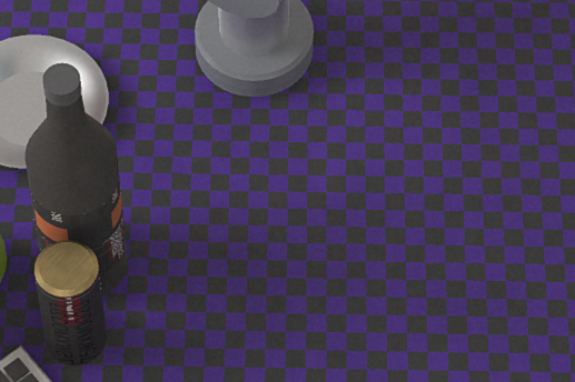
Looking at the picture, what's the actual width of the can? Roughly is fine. ~5 centimetres.
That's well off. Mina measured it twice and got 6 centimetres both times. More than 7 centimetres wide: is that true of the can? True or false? False.
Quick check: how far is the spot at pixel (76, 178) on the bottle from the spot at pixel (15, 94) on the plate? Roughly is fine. ~35 centimetres.
